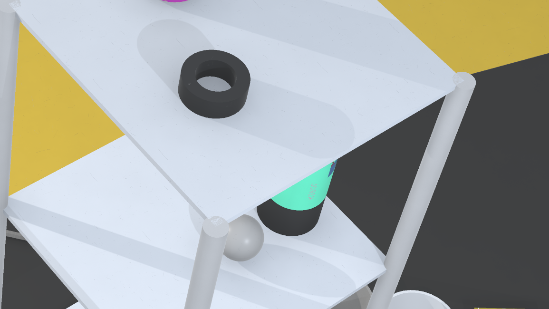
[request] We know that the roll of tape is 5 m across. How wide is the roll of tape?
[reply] 5 m can't be right. It looks like about 5 cm.
